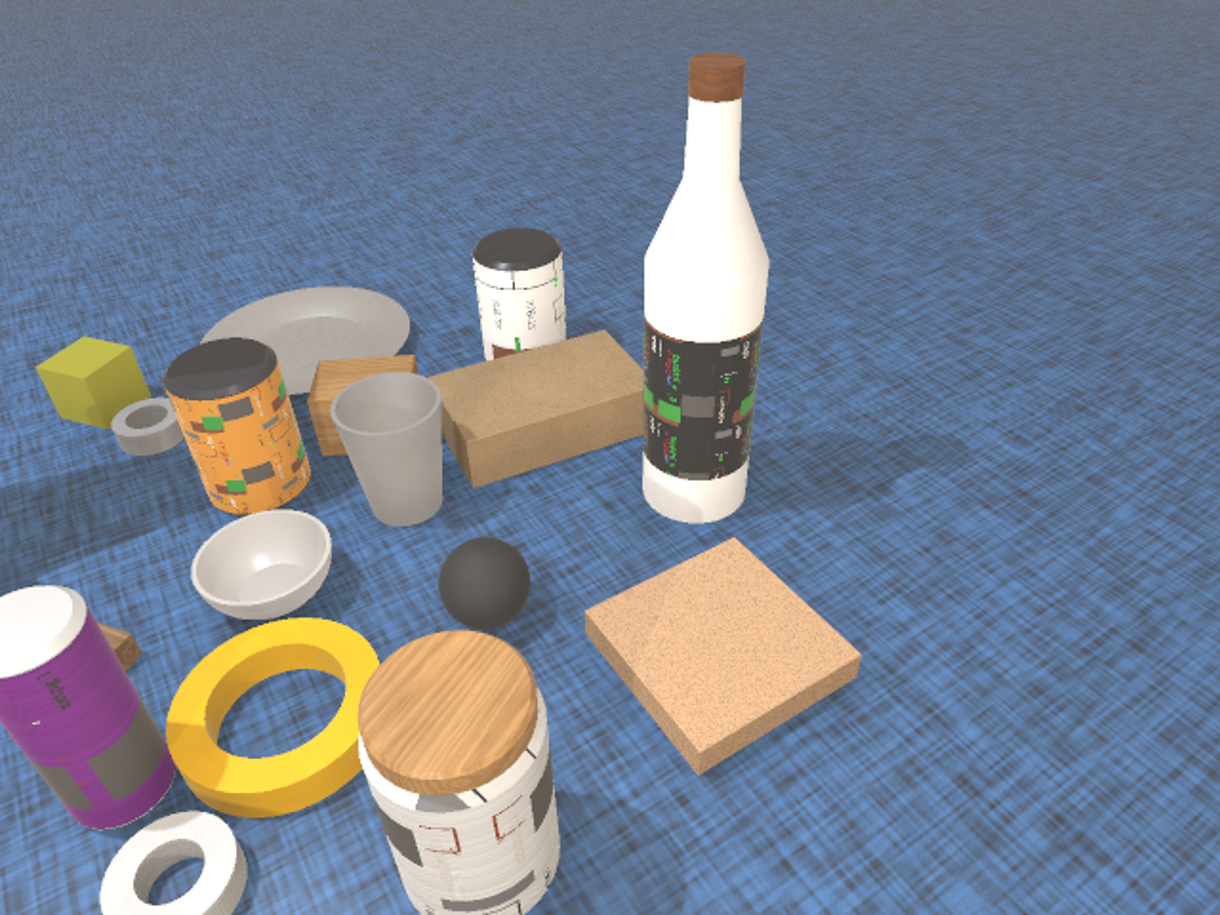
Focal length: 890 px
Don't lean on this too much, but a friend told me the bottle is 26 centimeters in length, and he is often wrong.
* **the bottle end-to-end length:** 30.2 centimeters
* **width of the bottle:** 7.2 centimeters
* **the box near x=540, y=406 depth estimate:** 66.8 centimeters
